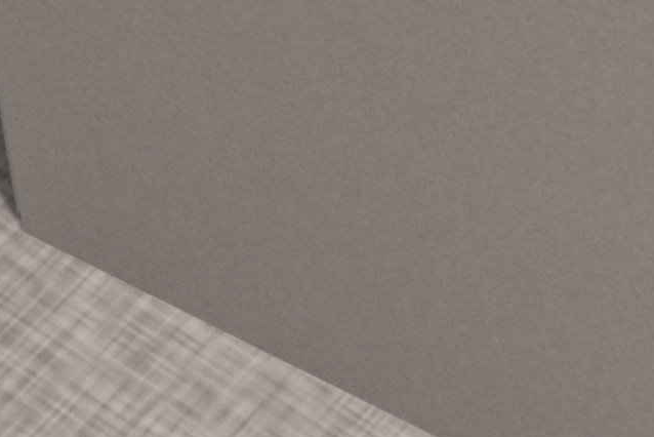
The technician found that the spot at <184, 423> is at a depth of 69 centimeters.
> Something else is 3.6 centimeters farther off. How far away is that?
72.6 centimeters
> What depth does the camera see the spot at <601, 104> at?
56.6 centimeters
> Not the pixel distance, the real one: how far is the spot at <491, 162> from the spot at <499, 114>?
1.6 centimeters
